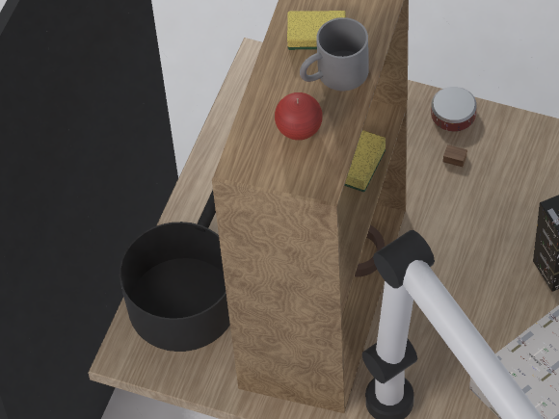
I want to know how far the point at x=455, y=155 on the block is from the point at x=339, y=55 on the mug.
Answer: Just about 0.7 meters.
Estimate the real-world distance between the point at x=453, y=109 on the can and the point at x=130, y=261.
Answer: It comes to 0.68 meters.
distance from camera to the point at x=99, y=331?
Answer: I'd estimate 4.21 meters.
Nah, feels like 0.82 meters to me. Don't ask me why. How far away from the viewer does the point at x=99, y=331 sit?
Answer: Its depth is about 4.21 meters.
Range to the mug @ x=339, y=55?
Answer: That's 3.08 meters.
